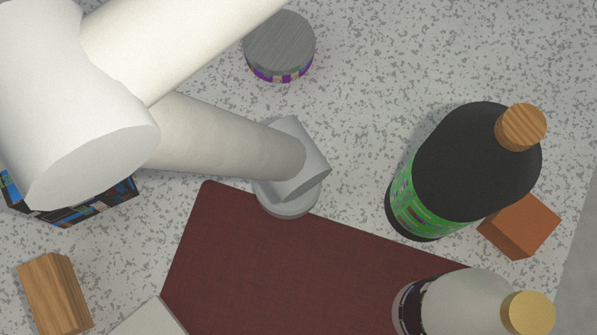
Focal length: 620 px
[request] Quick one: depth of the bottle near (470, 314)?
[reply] 47 centimetres
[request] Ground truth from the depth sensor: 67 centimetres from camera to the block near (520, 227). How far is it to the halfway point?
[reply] 33.5 centimetres
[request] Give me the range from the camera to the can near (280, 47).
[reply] 73.1 centimetres
